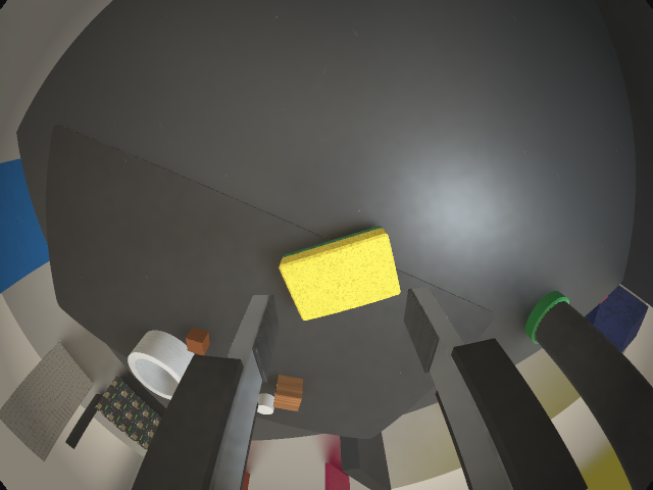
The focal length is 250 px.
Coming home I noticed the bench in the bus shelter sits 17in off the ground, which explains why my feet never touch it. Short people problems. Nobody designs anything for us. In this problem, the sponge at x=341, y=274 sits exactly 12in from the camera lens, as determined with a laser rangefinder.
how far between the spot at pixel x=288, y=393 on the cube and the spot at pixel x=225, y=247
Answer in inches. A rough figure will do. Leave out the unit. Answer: 11
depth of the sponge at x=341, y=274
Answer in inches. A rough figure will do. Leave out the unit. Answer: 12
